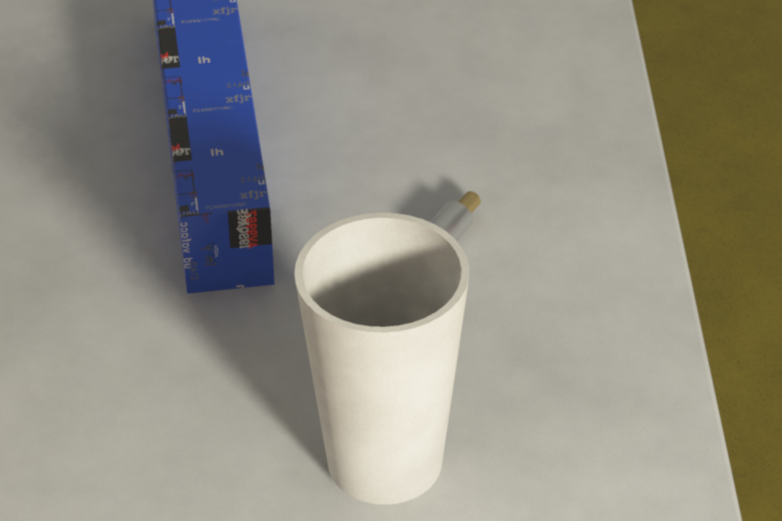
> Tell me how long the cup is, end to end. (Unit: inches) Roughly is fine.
About 5 inches.
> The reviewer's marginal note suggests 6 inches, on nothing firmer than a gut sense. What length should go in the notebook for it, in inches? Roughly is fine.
About 5 inches.
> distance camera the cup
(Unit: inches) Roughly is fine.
About 37 inches.
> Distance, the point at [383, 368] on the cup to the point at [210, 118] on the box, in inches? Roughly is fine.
About 8 inches.
